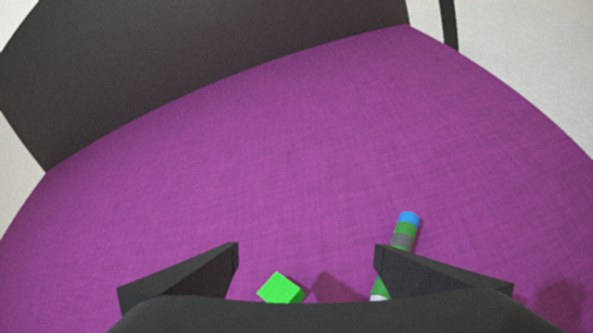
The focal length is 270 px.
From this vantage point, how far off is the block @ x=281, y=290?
19.8 cm
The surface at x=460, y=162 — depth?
24.8 cm
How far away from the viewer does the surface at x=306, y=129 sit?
38.6 cm
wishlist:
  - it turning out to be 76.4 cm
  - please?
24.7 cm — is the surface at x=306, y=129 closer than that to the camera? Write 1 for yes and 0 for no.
0
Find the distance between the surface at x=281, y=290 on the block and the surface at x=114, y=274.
25.1 cm
